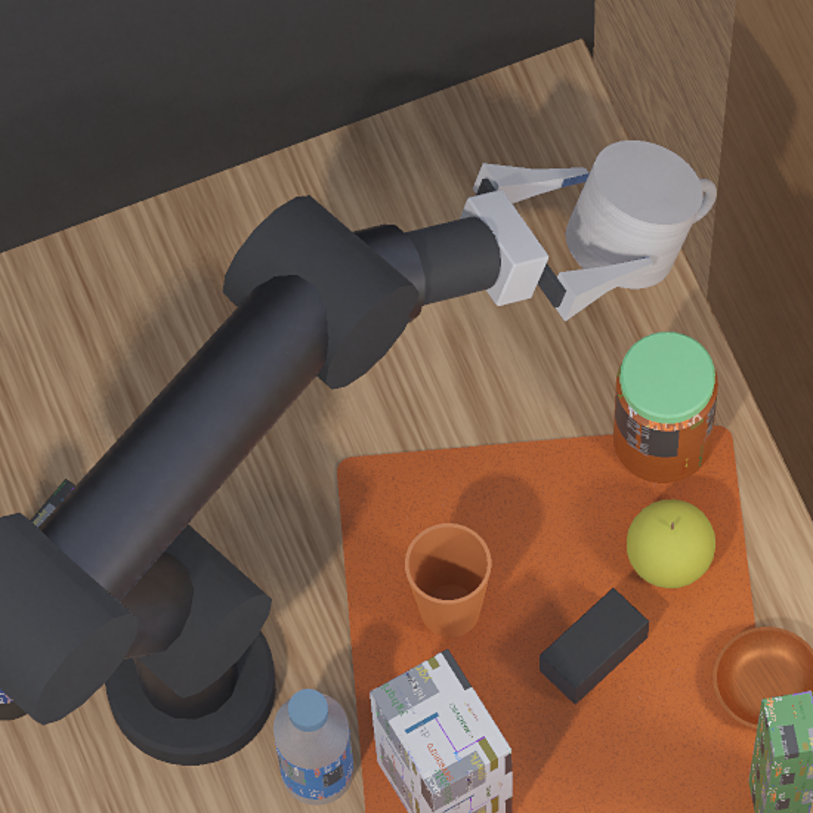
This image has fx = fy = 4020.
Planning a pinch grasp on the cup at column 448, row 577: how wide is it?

0.06 m

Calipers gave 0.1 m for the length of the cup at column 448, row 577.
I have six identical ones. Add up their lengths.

0.6 m

